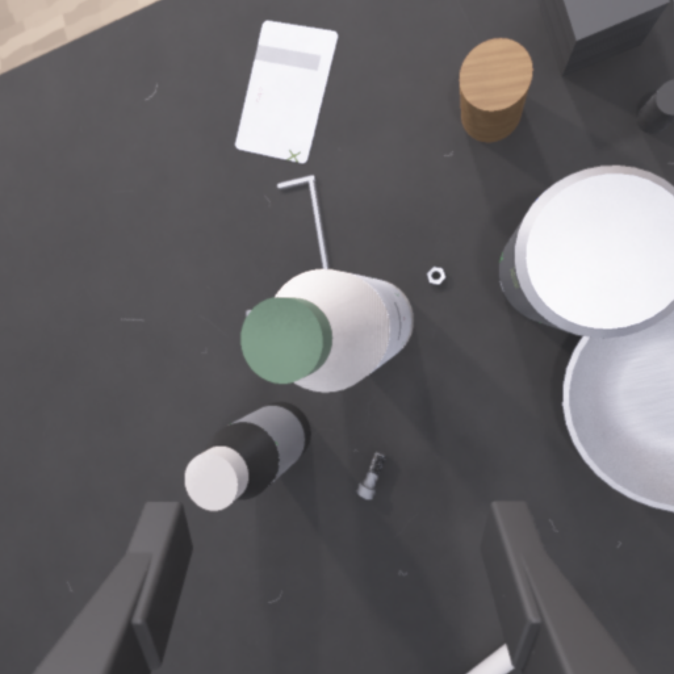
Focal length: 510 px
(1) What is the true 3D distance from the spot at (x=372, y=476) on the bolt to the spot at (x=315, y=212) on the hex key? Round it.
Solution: 7 in
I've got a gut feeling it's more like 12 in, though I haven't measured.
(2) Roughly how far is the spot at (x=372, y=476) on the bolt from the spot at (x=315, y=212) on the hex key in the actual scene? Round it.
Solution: 7 in
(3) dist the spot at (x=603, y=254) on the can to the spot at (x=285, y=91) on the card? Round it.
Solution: 10 in
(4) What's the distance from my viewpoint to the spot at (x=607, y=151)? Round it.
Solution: 12 in
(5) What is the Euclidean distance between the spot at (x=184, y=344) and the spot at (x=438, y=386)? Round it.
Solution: 7 in
